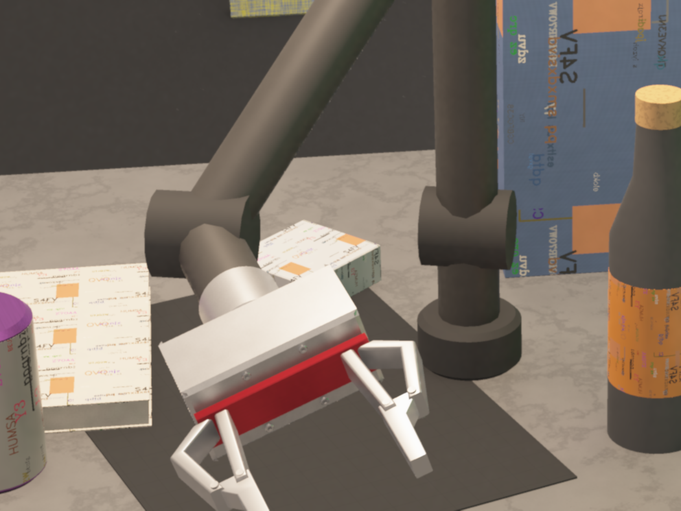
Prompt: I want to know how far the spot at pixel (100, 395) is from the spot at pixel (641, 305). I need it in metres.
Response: 0.36 metres or so.

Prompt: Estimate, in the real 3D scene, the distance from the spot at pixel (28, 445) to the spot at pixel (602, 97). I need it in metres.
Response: It comes to 0.48 metres.

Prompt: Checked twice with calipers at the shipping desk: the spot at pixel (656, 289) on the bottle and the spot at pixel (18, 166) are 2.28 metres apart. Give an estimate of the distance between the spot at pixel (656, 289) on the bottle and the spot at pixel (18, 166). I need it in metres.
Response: The stated value is 2.28 metres.

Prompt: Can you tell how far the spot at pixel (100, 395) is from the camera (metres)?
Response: The depth is 1.62 metres.

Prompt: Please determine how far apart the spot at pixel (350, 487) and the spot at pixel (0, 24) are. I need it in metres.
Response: 2.83 metres

